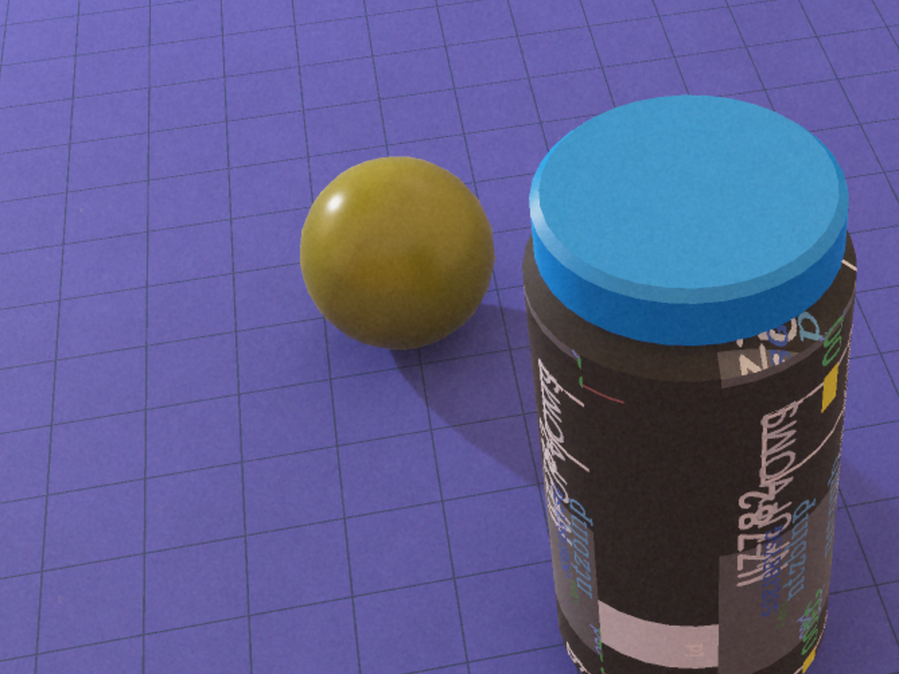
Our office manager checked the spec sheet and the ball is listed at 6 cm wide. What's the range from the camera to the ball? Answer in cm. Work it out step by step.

Real span ~ 6.0 cm, as given
Edges: (300, 252), (493, 252)
Span in the image = 493 - 300 = 193 px
Focal length ~ 1660 px
Distance = focal length * real span / span in the image = 1660 * 6.0 / 193 = 51.6 cm
